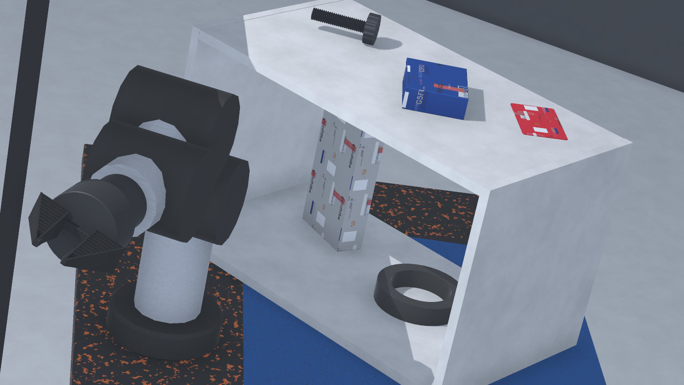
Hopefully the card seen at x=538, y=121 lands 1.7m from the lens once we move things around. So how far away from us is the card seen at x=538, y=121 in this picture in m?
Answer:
2.3
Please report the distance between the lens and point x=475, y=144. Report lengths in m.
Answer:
2.2
